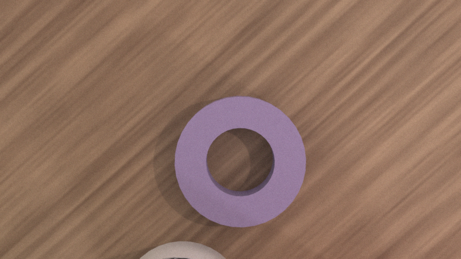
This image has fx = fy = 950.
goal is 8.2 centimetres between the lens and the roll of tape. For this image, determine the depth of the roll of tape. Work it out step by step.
True span ≈ 6.1 cm
Edges: (192, 117), (288, 206)
Span in the image = sqrt((288 - 192)^2 + (206 - 117)^2) = 131 px
Depth = focal length * true span / span in the image = 950 * 6.1 / 131 = 44.2 cm
